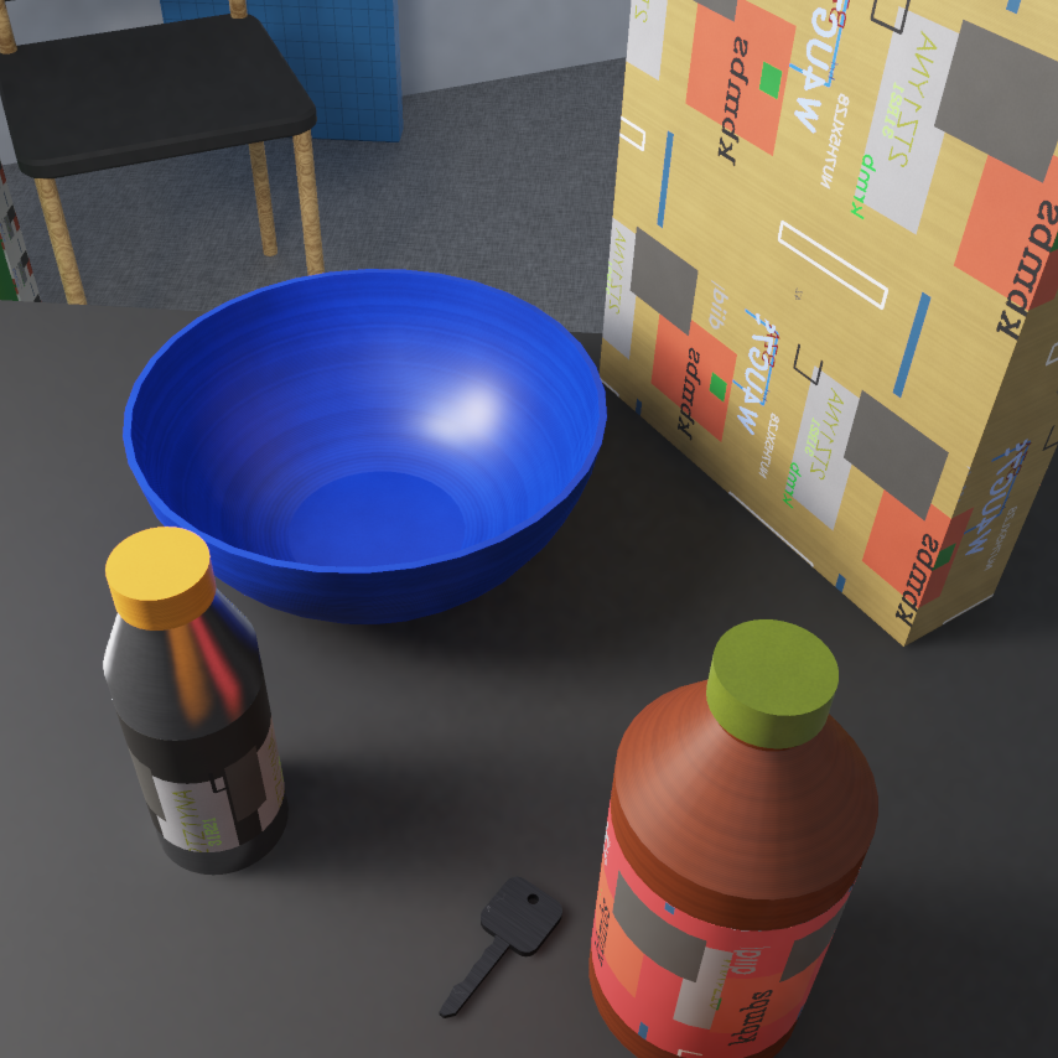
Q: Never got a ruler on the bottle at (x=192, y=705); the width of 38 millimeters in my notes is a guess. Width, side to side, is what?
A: About 46 millimeters
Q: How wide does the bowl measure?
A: About 190 millimeters
